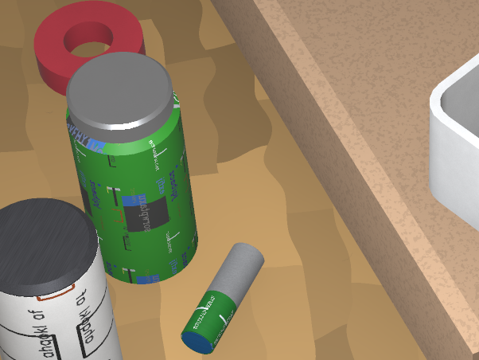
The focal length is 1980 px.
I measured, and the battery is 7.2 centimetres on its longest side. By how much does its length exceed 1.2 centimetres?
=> 6 centimetres
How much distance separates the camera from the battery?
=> about 114 centimetres
